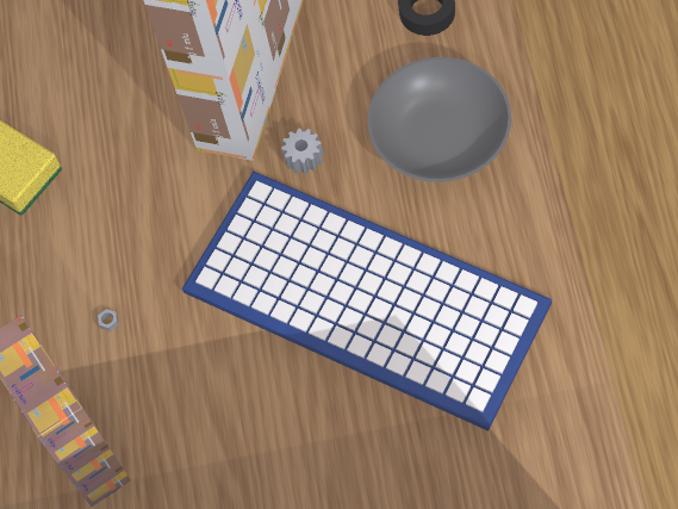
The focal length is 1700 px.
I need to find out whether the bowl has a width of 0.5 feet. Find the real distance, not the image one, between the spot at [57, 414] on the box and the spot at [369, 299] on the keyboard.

Roughly 1 foot in a straight line.

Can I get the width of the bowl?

About 0.4 feet.

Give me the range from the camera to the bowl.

Depth: 5.2 feet.

